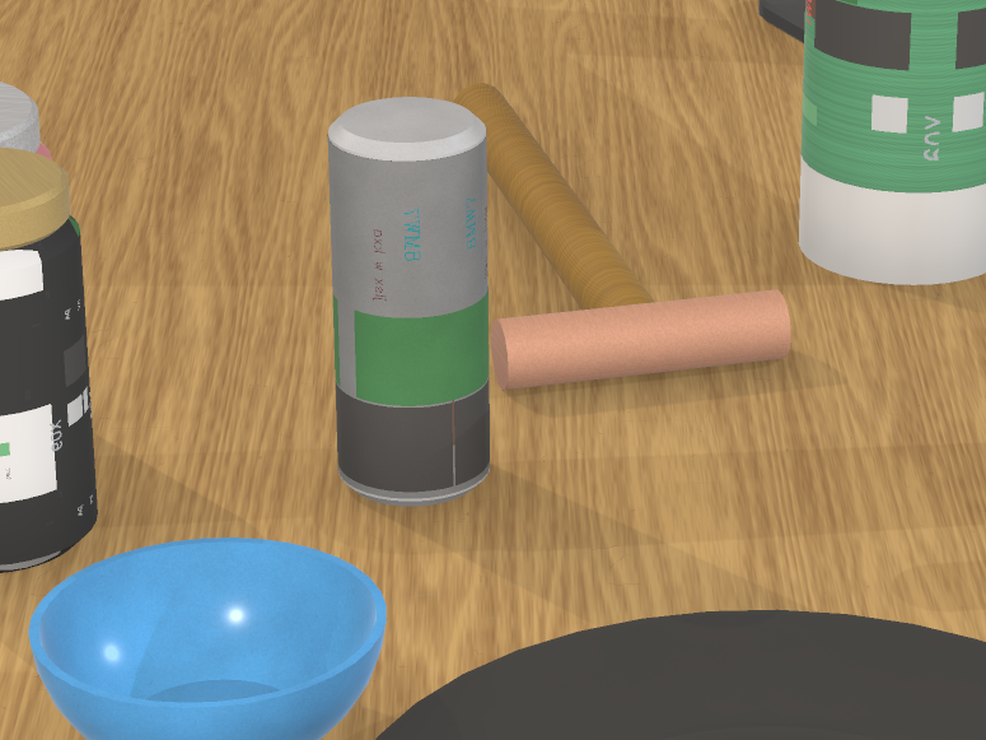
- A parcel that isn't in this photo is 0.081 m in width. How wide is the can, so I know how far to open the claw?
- 0.052 m
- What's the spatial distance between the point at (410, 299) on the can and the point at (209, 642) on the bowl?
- 0.144 m
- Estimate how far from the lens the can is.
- 1.099 m
